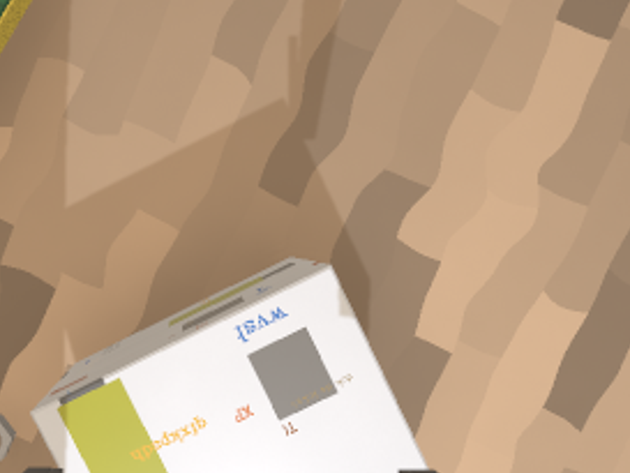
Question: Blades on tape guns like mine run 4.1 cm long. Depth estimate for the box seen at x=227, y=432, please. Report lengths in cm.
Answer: approximately 21.3 cm

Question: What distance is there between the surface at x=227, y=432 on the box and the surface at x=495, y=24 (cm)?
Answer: approximately 18.9 cm

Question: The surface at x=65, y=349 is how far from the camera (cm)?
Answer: approximately 29.1 cm

